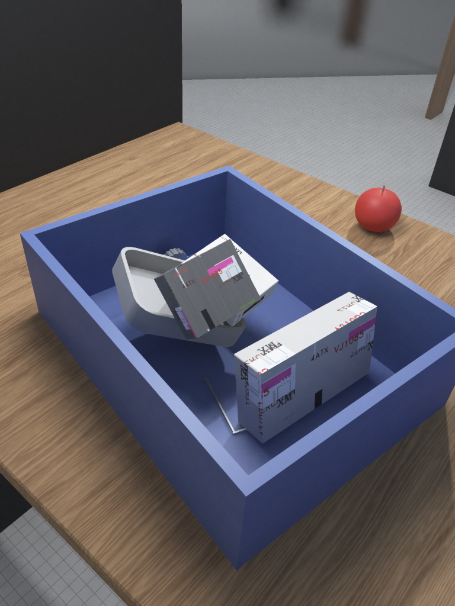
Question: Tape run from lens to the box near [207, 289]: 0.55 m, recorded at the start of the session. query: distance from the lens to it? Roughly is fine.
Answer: 0.55 m

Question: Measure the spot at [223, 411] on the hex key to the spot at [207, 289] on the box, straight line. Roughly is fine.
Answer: about 0.14 m

